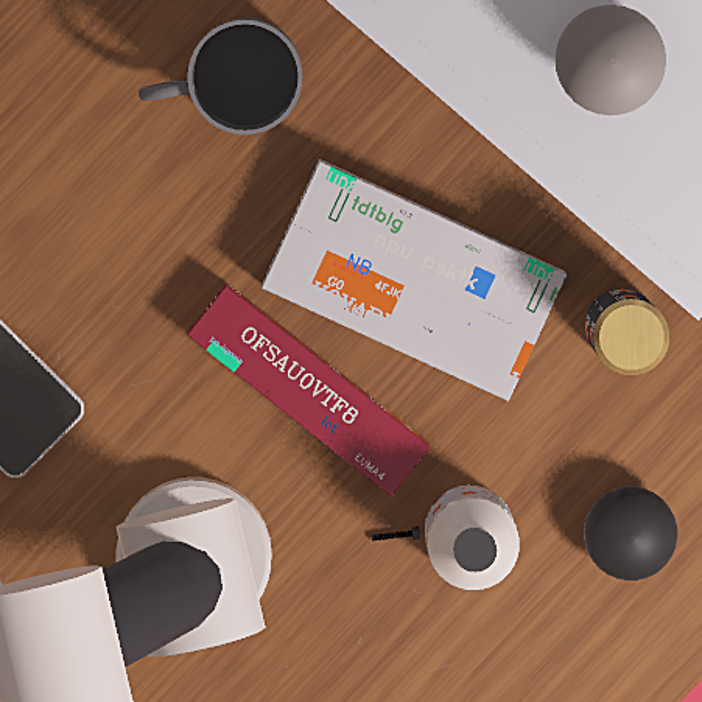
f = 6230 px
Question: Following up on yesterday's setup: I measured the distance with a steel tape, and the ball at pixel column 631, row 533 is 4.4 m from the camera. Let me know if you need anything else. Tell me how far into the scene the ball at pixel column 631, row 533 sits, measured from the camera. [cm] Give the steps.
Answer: Depth = 440.0 cm (given)
Answer: 440.0 cm
